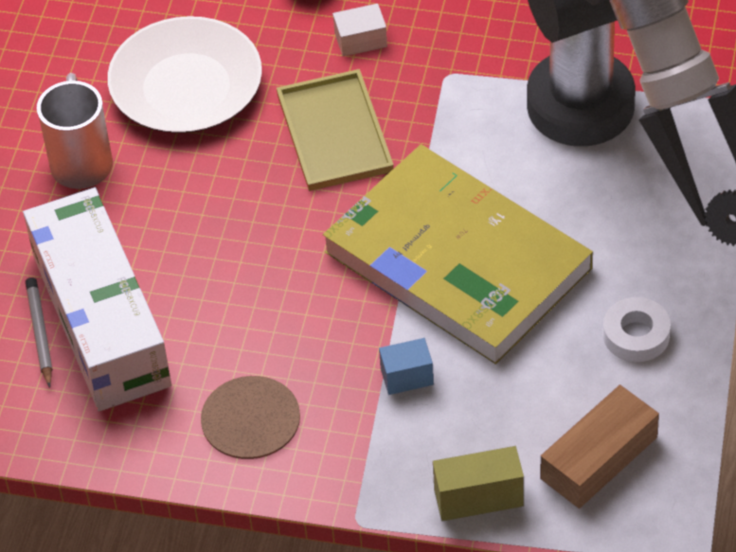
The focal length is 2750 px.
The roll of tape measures 6cm across.
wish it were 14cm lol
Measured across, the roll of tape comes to 6cm.
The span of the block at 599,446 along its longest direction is 12cm.
